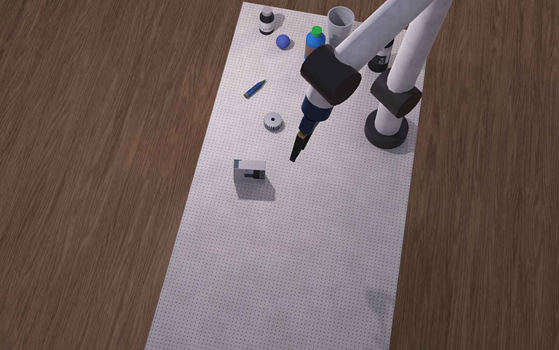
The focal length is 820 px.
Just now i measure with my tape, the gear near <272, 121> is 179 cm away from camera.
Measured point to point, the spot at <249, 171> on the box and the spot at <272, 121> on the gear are 16 cm apart.
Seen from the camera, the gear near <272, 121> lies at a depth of 179 cm.
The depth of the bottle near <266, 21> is 189 cm.
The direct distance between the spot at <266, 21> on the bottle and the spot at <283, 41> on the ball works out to 6 cm.
